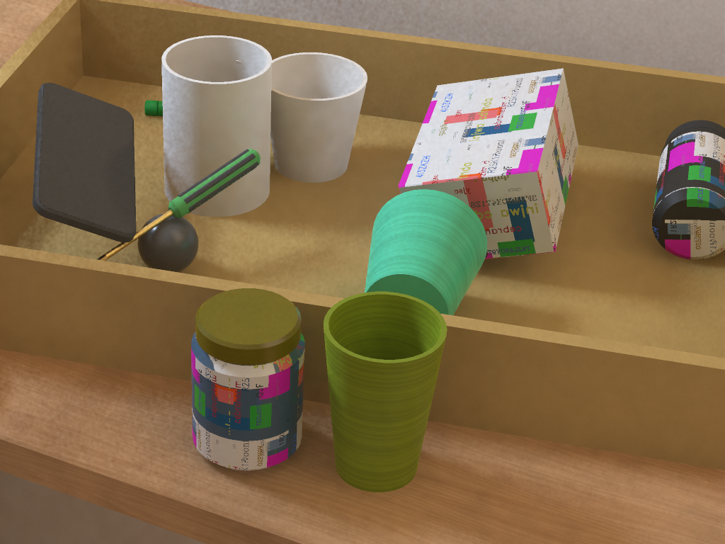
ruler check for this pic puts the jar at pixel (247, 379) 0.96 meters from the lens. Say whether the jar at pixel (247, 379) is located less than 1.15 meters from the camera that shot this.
Yes

